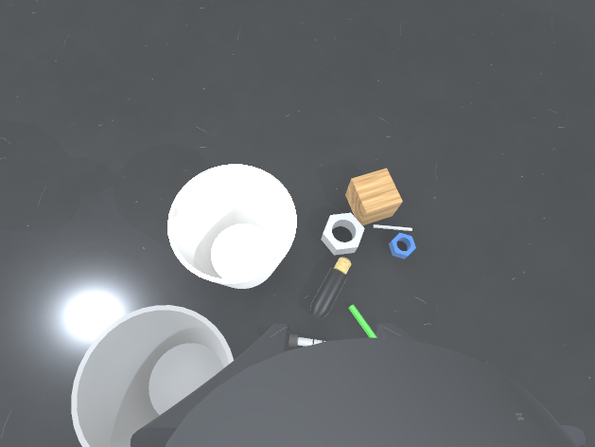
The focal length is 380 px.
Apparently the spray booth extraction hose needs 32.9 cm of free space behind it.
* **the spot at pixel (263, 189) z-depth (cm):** 29.3
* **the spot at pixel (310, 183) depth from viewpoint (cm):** 36.7
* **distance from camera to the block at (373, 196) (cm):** 32.7
